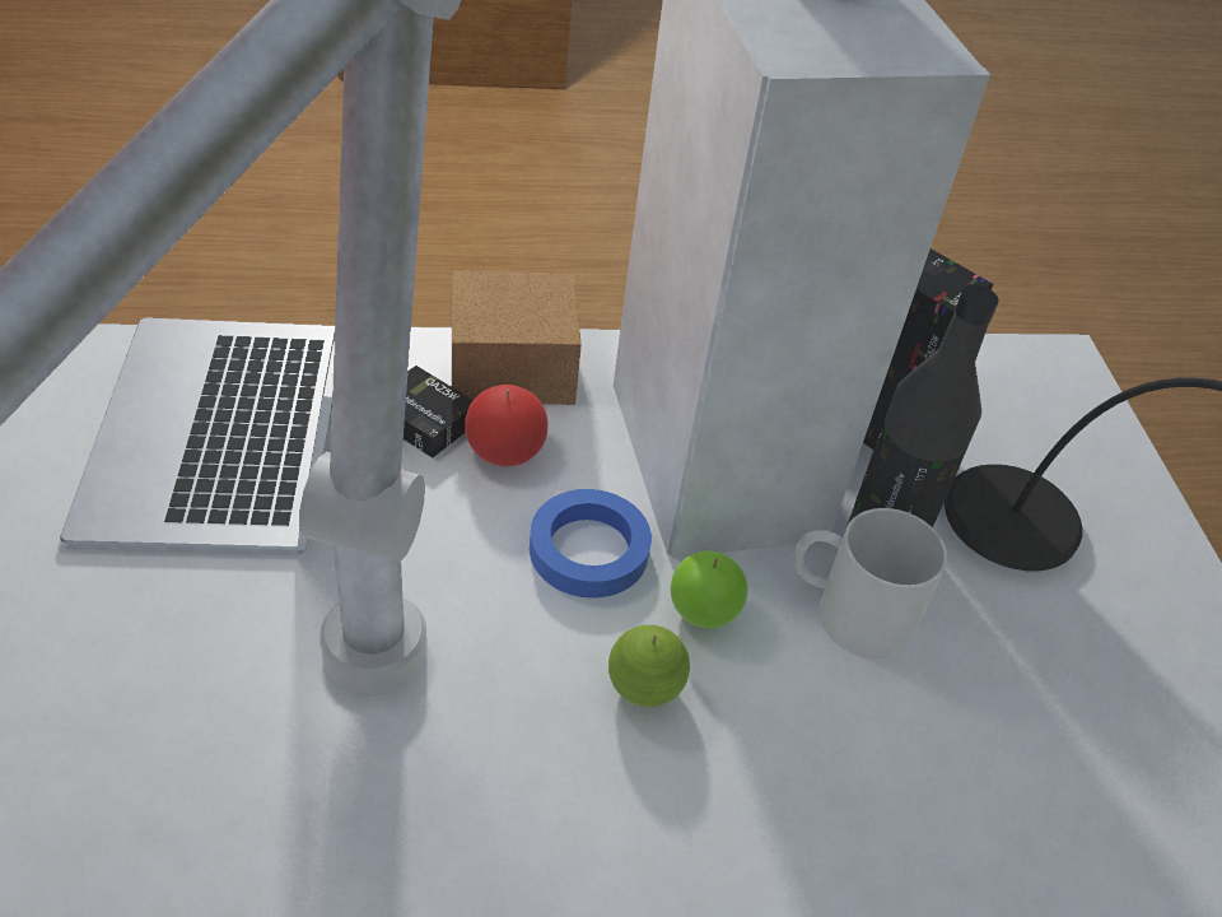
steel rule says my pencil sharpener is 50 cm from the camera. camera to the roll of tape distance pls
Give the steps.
True size ≈ 11.2 cm
Edges: (530, 543), (651, 543)
Size in the image = 651 - 530 = 121 px
Focal length ≈ 1190 px
Distance from the camera = focal length * true size / size in the image = 1190 * 11.2 / 121 = 110.1 cm
